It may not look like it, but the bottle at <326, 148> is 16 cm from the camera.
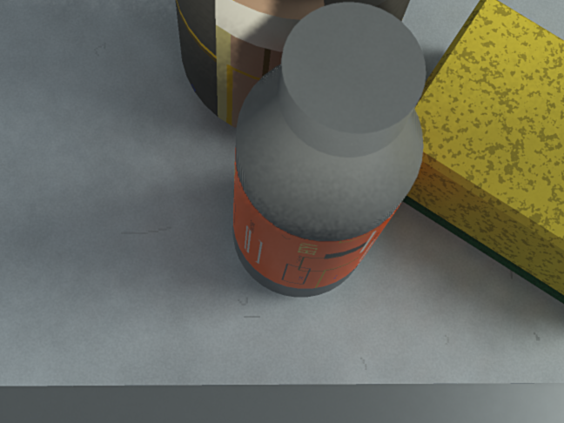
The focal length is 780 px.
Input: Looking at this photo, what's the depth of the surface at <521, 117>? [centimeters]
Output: 24.4
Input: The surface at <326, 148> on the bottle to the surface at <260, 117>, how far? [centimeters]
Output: 2.4
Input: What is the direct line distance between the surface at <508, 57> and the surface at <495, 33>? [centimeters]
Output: 0.9
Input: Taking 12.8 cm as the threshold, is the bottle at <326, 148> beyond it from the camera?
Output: yep
